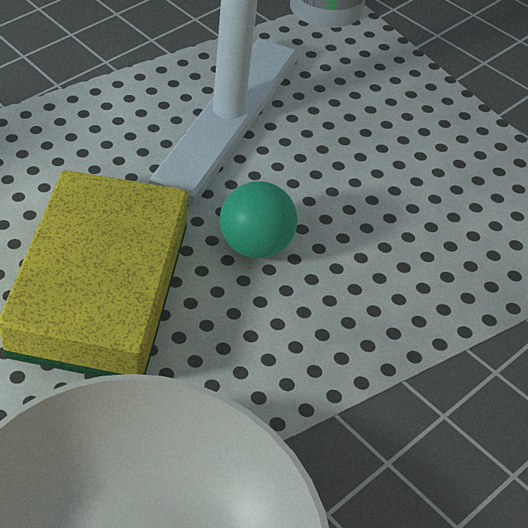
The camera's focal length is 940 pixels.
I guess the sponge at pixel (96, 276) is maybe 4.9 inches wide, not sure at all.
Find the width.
Around 3 inches, I'd say.
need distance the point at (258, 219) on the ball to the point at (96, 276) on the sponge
The distance is about 3.6 inches.
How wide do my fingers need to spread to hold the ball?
1.6 inches wide.
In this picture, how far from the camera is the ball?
Around 19.8 inches.
